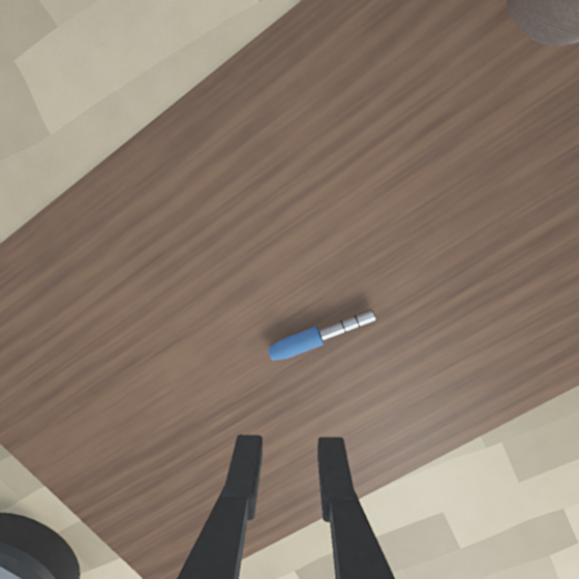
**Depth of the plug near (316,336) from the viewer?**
17.4 cm

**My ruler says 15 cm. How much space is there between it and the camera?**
15 cm

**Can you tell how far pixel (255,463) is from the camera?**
7 cm

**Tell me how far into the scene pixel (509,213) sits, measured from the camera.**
14.4 cm

